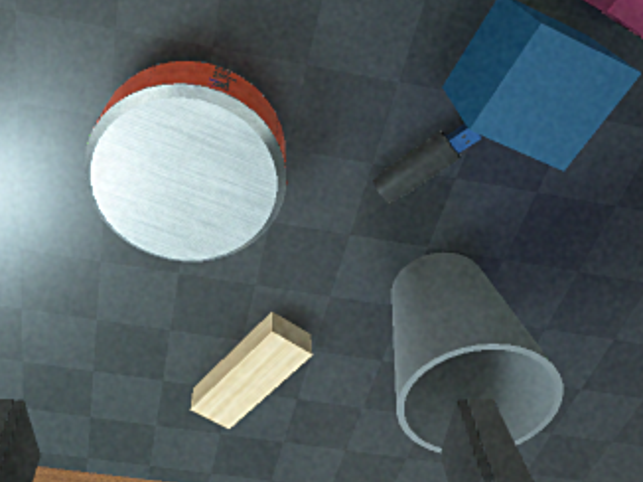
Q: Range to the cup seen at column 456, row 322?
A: 276 millimeters.
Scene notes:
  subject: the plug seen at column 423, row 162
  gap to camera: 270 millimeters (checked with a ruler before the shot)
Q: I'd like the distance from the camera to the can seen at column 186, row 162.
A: 238 millimeters.
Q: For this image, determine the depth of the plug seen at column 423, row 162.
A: 270 millimeters.
